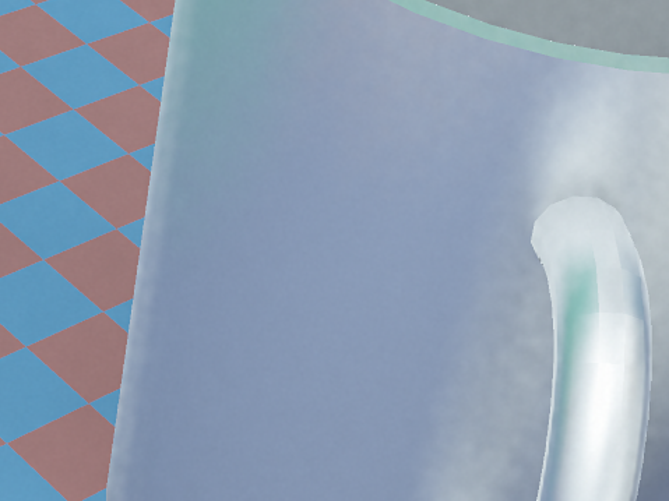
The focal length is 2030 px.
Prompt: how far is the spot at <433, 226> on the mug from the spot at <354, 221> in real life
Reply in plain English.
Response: Just about 0.01 metres.

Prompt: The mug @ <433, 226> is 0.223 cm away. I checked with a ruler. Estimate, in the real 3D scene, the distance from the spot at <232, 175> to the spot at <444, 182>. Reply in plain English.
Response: Estimated: 0.03 metres.

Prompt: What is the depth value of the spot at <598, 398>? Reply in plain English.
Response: The camera is 0.201 metres from the spot at <598, 398>.

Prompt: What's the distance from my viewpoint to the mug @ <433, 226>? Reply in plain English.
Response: It looks closer to 0.223 metres, so I'd double-check that 0.223 cm.

